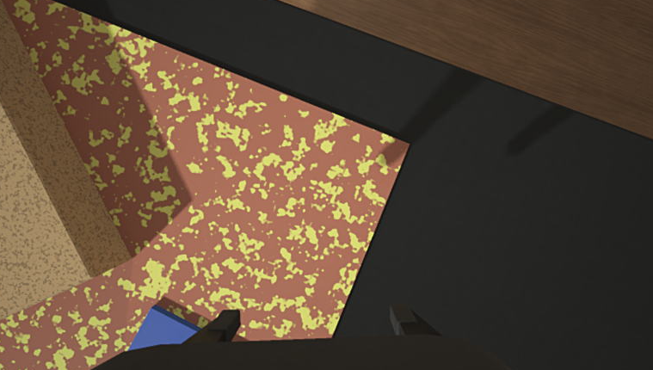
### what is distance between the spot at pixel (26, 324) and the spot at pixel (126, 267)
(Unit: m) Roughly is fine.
0.07 metres or so.

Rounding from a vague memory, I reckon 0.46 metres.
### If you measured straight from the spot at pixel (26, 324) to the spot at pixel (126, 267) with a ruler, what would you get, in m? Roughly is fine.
My estimate is 0.07 metres.

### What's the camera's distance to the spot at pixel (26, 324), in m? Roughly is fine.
It's about 0.2 metres away.

